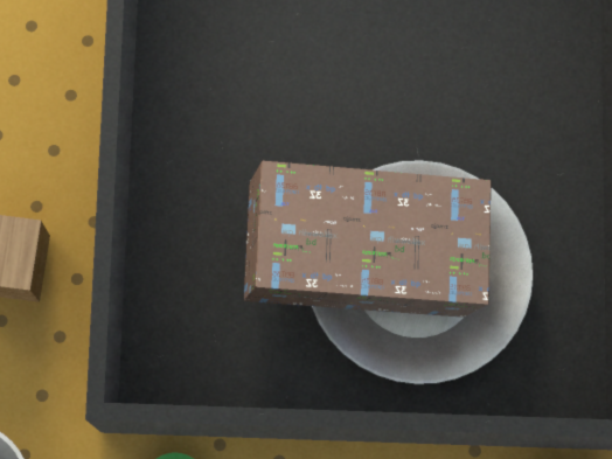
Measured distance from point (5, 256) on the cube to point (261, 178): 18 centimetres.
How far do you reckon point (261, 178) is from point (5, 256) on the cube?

18 centimetres.

